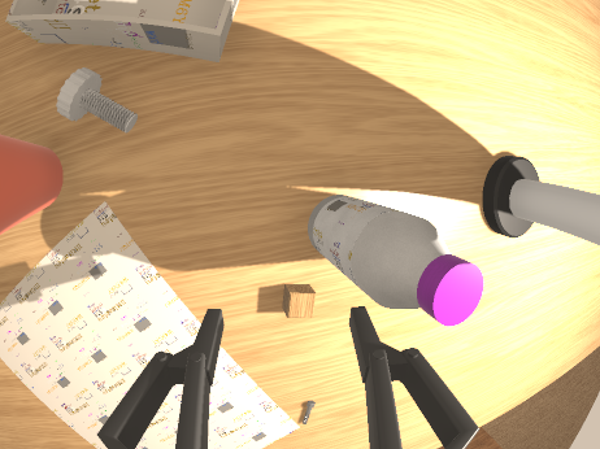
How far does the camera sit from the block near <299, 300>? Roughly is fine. 0.25 meters
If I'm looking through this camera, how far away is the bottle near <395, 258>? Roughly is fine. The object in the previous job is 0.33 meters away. 0.15 meters
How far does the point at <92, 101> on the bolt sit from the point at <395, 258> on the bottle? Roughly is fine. 0.22 meters
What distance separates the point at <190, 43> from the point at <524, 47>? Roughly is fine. 0.37 meters
